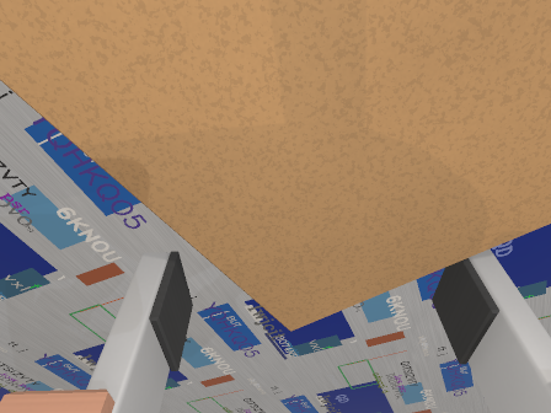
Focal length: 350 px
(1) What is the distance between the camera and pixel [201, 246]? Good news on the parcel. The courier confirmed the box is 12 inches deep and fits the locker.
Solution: Looks like 3.3 inches.
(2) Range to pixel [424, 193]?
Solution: Estimated at 3 inches.
